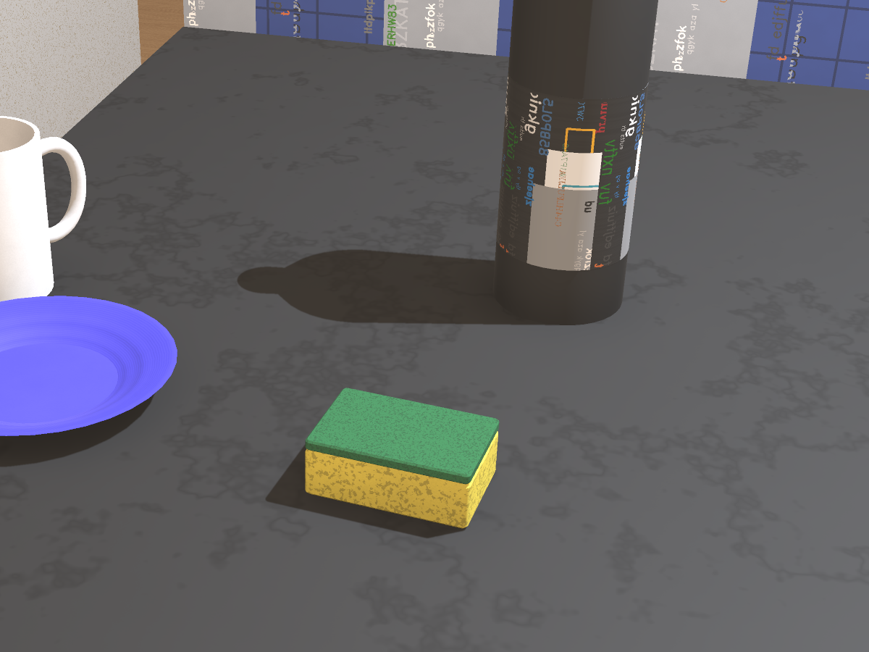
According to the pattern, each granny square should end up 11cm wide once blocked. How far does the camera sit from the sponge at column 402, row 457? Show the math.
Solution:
Real span ≈ 10.1 cm
Edge pixels: (307, 437), (492, 476)
Span in the image = √((492 - 307)² + (476 - 437)²) = 189 px
Focal length ≈ 1430 px
Depth = focal length × real span / span in the image = 1430 × 10.1 / 189 = 76.4 cm
